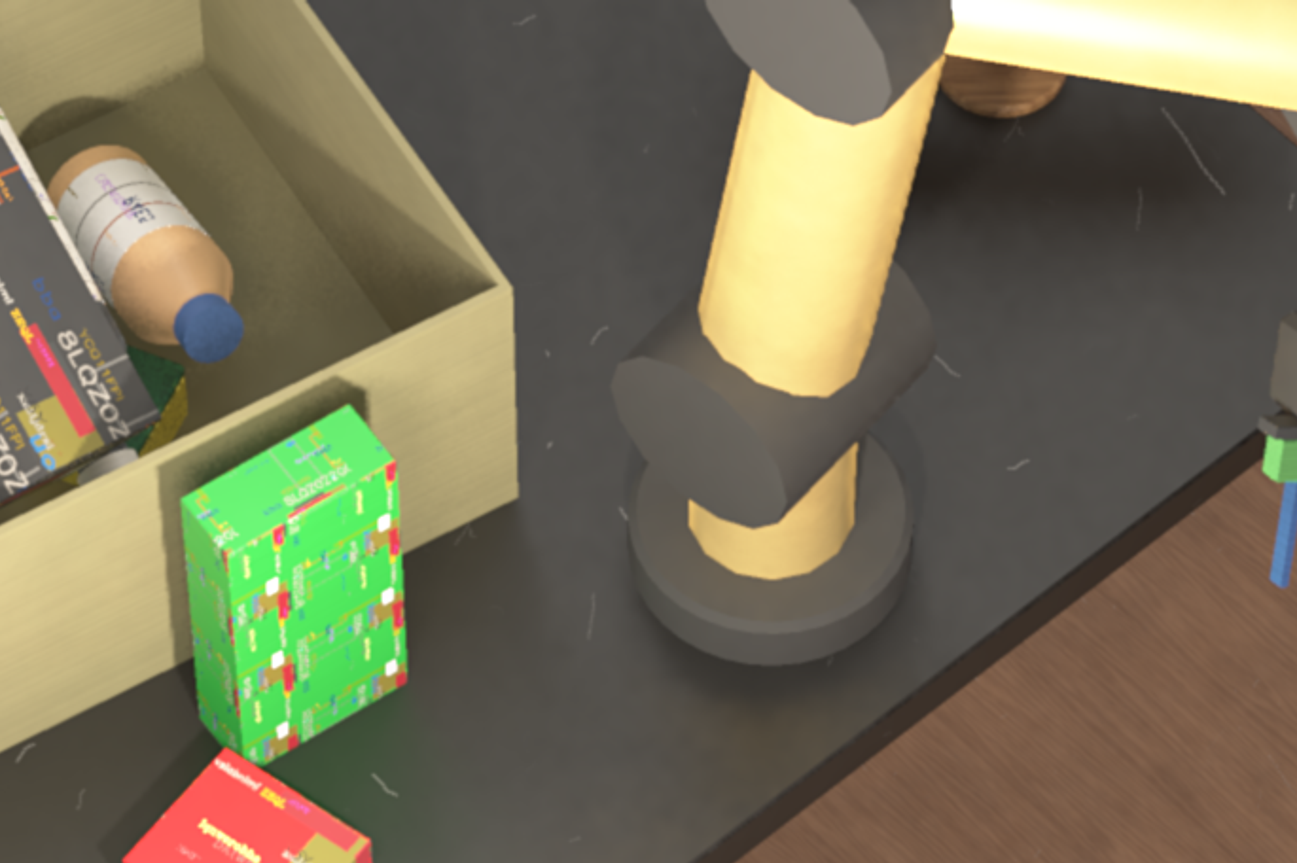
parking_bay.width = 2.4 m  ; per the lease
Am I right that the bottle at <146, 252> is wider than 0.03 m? Yes
